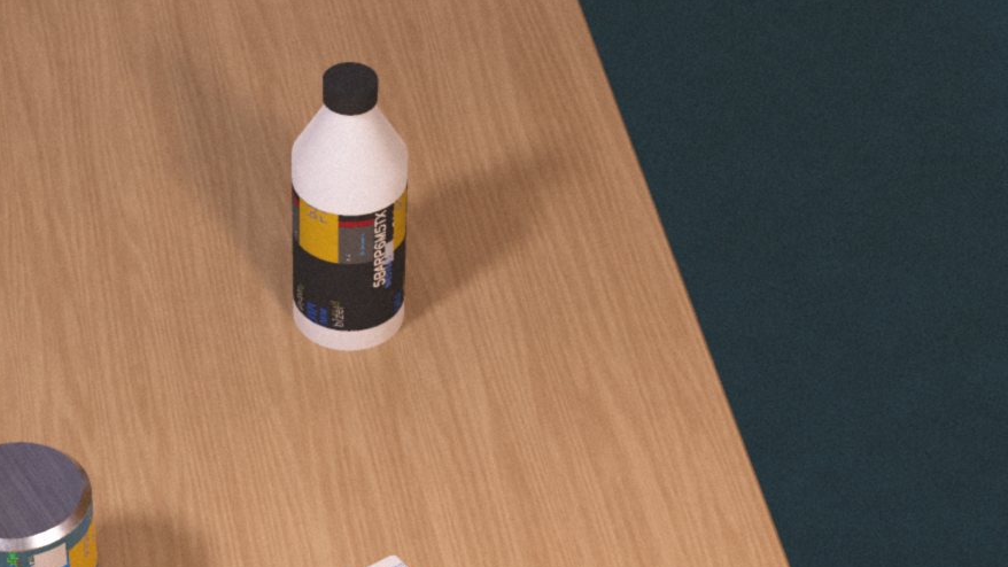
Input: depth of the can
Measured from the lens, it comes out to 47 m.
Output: Roughly 1.45 m. The 47 m figure must have the wrong number or unit.
